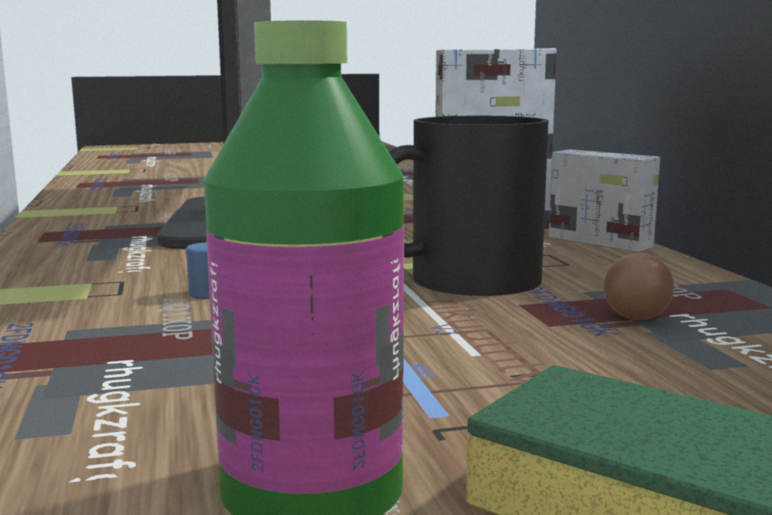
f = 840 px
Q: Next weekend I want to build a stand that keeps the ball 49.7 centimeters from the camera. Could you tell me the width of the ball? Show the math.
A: Depth ≈ 48.9 cm
Edge pixels: (614, 262), (663, 311)
Span in pixels = √((663 - 614)² + (311 - 262)²) = 69 px
Real span = depth · span in pixels / focal length = 48.9 · 69 / 840 = 4.0 cm
